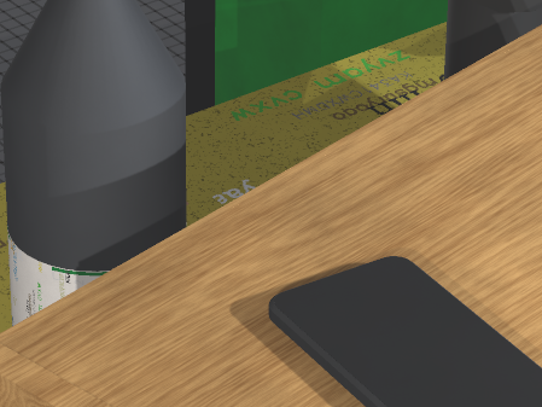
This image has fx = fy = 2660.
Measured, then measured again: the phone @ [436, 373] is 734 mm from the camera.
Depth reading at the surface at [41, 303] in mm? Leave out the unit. 921
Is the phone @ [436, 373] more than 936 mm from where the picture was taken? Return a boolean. False
